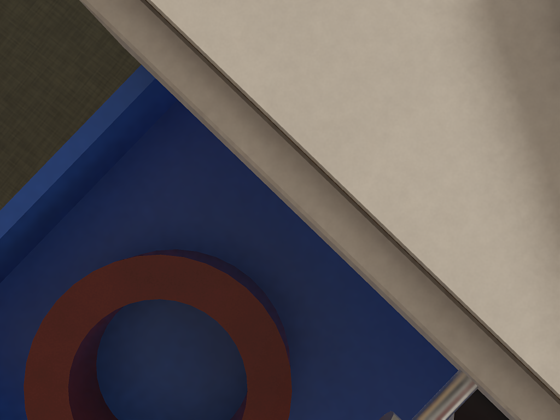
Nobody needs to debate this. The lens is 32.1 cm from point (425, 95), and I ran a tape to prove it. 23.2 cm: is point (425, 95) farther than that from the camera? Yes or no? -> yes
